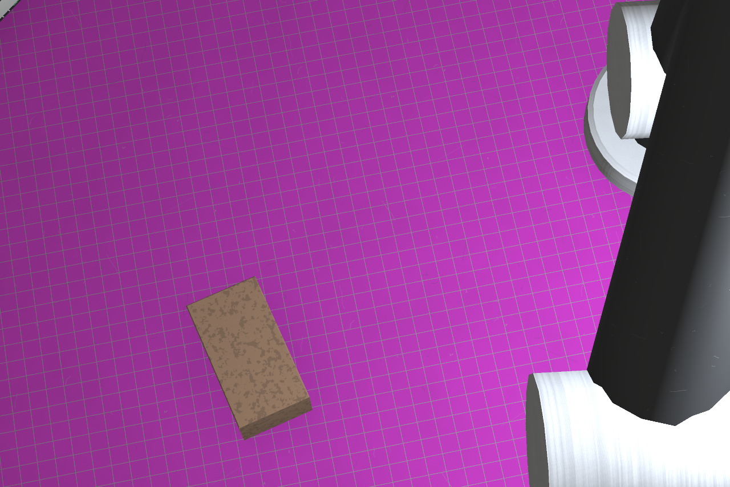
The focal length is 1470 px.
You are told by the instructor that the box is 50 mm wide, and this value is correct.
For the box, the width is 50 mm.
